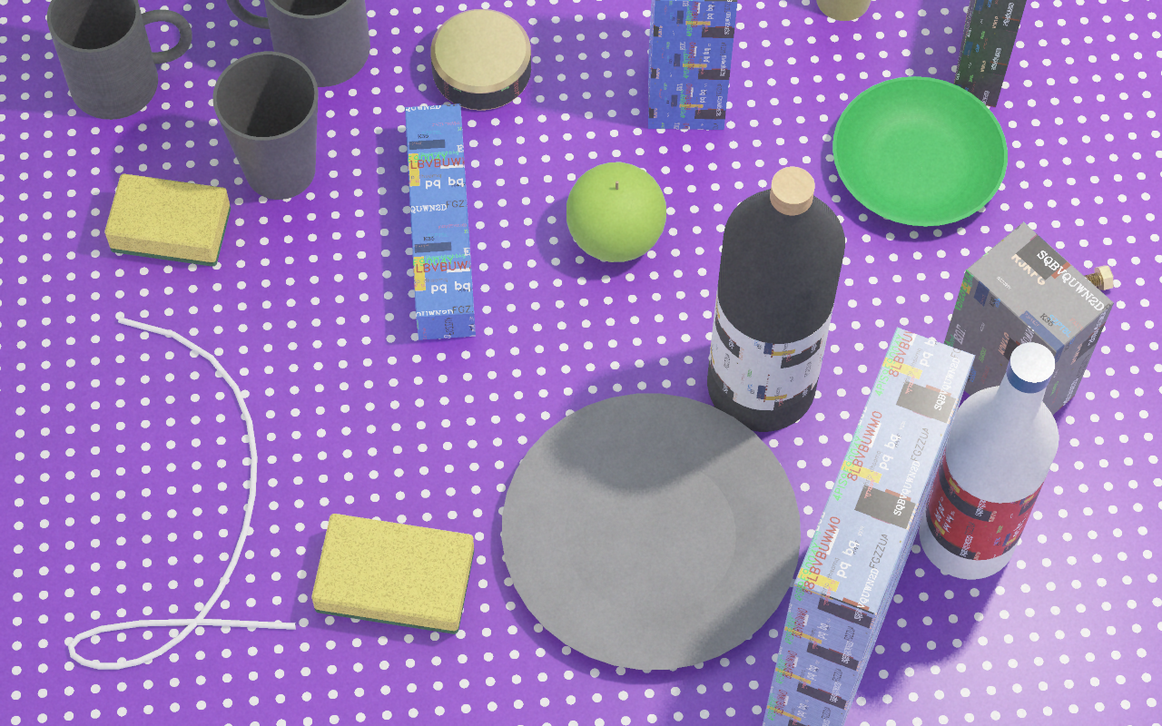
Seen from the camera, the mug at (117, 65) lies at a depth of 2.02 meters.
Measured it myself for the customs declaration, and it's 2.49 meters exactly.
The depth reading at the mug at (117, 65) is 2.49 meters.
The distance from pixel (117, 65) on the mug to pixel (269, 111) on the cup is 0.16 meters.
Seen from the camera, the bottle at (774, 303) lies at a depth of 2.17 meters.
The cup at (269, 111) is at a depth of 2.51 meters.
